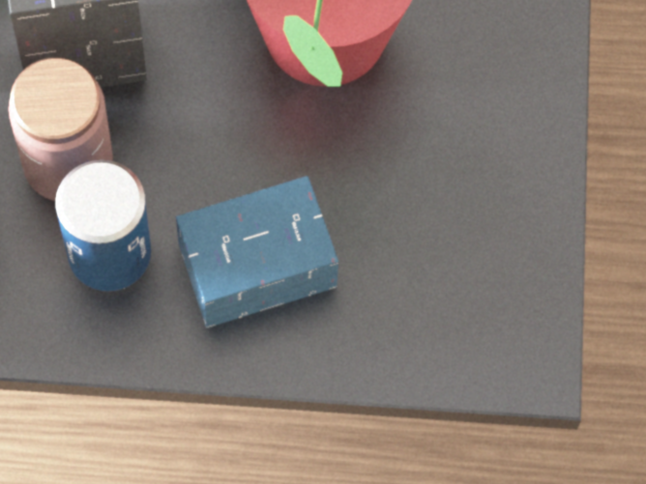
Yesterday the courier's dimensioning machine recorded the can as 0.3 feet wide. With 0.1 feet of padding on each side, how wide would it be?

0.5 feet

